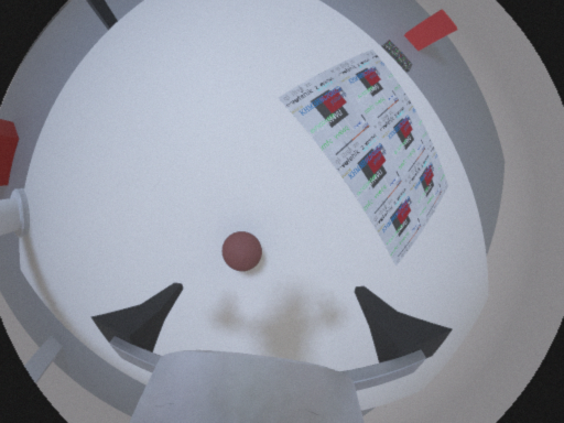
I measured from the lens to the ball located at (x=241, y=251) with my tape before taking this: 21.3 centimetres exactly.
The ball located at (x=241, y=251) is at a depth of 21.3 centimetres.
